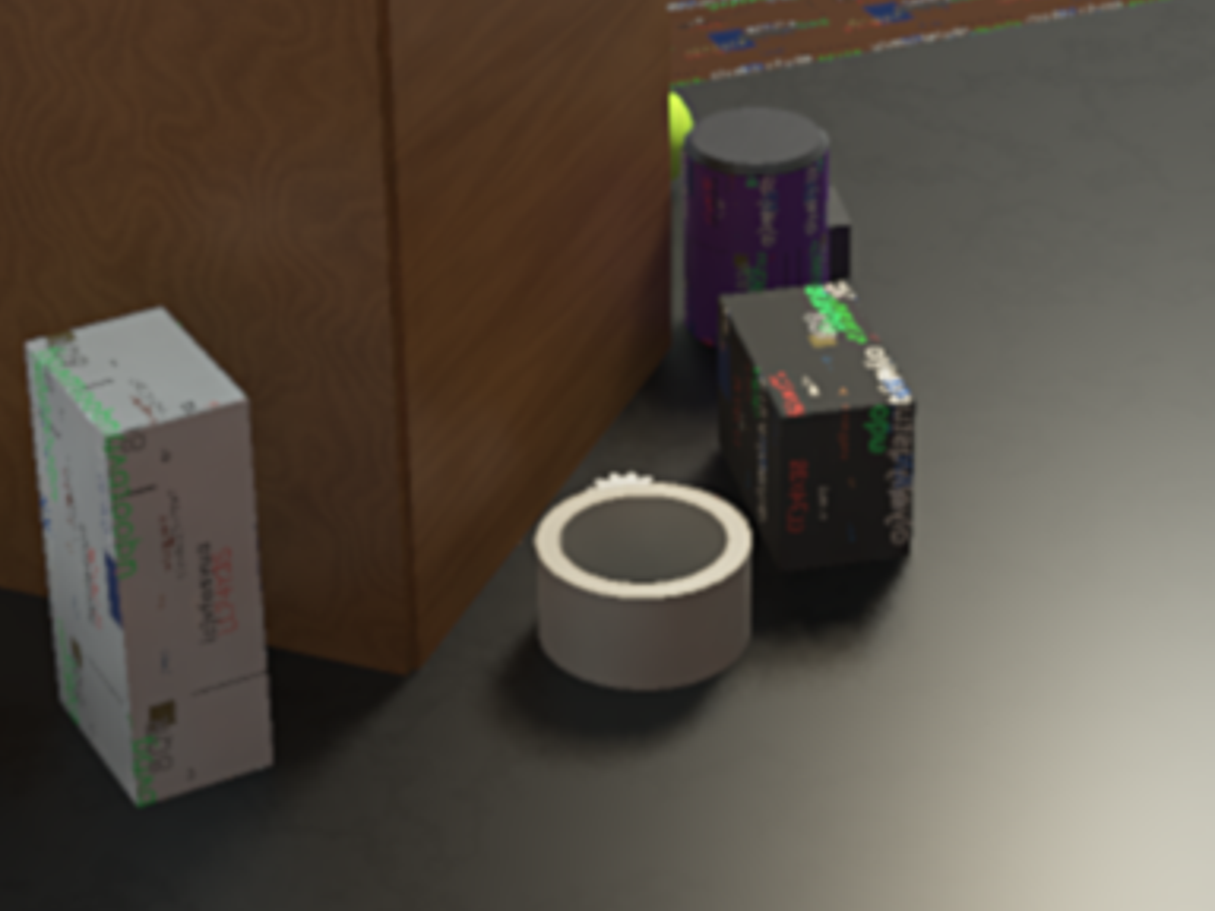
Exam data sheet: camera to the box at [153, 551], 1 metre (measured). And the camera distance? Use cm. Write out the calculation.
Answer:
Depth = 100.0 cm, as given
So the depth is 100.0 cm.
